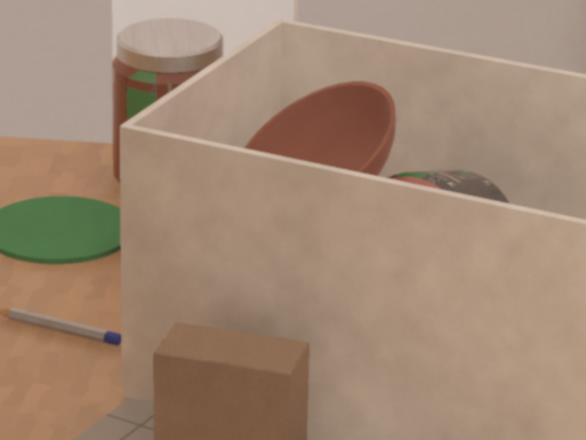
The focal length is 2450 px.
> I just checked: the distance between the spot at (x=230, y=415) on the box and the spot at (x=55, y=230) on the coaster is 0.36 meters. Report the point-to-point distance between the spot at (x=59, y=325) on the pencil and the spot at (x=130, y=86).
0.22 meters
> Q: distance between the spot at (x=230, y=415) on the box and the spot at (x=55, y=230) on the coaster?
0.36 meters
